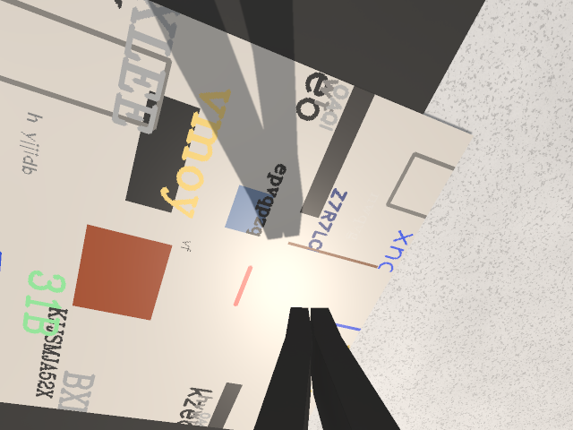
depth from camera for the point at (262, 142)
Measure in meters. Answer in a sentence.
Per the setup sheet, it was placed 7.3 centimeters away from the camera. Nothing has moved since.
In camera coordinates, the point at (262, 142) has a depth of 0.073 meters.

